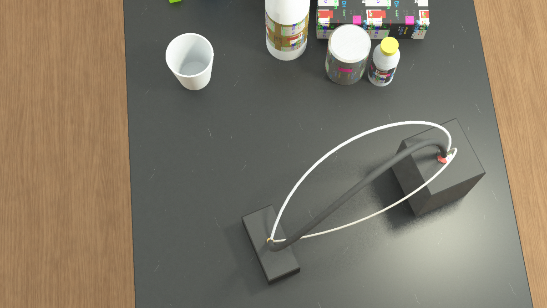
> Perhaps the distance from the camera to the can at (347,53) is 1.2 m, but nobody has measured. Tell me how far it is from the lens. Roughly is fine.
1.4 m.
